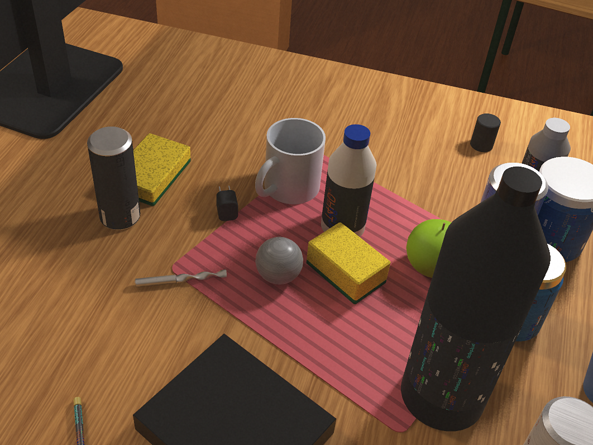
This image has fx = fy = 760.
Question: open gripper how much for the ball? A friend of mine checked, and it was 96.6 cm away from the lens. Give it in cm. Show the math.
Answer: Depth ≈ 96.6 cm (given)
Endpoints: (256, 260), (302, 260)
Apparent span = 302 − 256 = 46 px
Actual span = depth × apparent span ÷ focal length = 96.6 × 46 ÷ 760 = 5.8 cm
